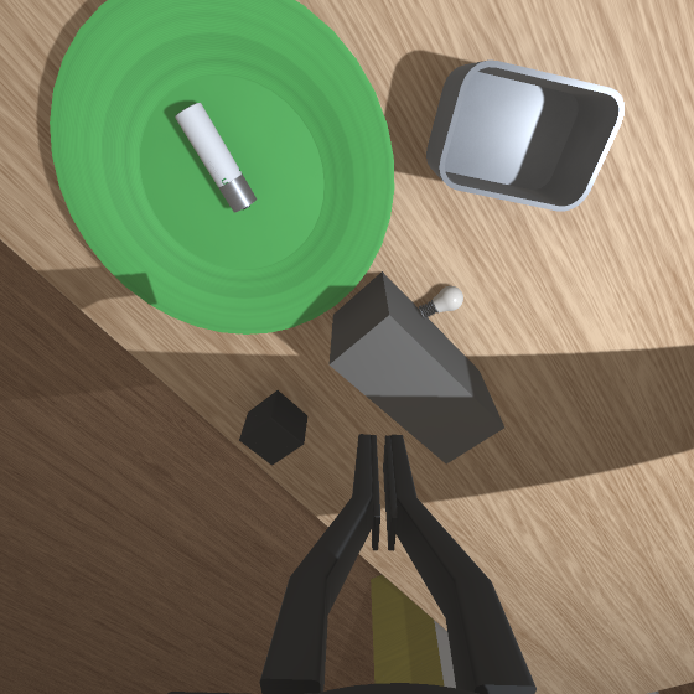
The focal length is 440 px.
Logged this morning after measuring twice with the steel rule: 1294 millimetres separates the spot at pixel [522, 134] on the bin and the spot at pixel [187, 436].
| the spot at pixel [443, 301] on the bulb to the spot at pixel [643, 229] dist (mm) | 133 |
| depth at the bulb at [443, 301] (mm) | 289 |
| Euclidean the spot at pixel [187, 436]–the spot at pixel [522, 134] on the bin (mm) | 1294 |
